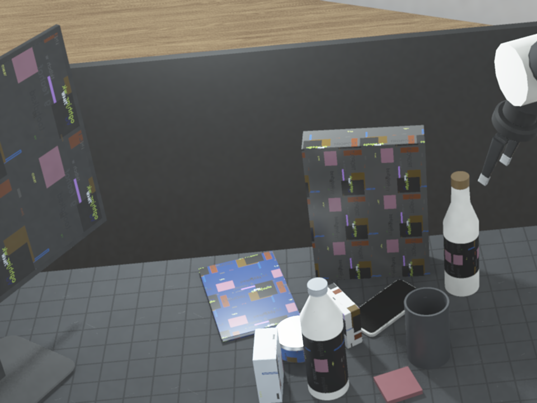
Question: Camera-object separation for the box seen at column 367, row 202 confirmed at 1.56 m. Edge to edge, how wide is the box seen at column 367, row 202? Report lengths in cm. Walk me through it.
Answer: Depth ≈ 156.0 cm (your figure)
Opposite edges: (308, 205), (427, 200)
Size in pixels = √((427 − 308)² + (205 − 200)²) = 119 px
Focal length ≈ 1120 px
Actual size = depth × size in pixels / focal length = 156.0 × 119 / 1120 = 16.6 cm
